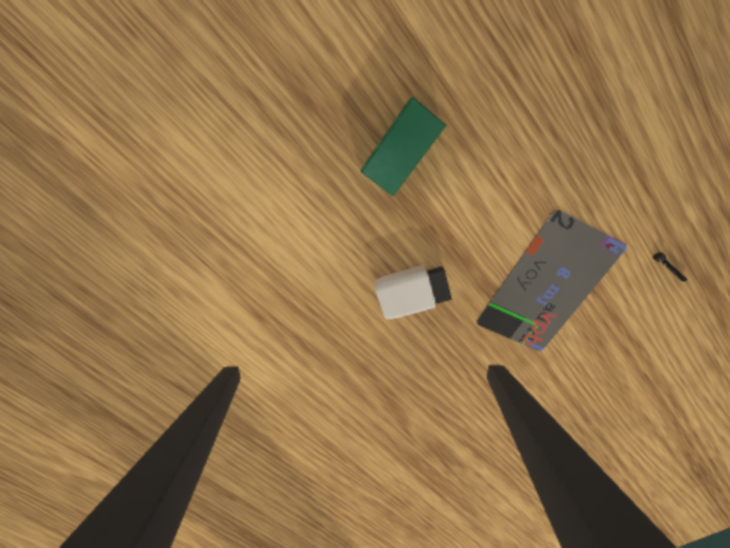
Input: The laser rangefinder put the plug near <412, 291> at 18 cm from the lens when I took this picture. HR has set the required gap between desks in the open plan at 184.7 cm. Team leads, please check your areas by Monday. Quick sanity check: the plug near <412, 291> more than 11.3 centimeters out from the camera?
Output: yes
